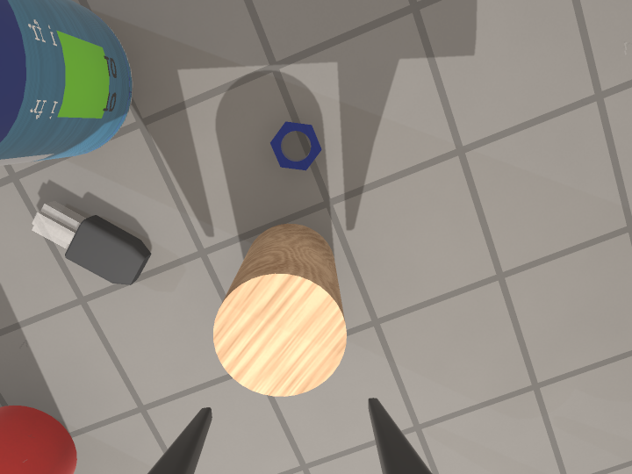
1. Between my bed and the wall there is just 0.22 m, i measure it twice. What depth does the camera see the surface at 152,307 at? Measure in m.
0.186
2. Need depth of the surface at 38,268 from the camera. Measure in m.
0.182
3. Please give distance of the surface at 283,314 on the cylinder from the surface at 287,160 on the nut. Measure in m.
0.065
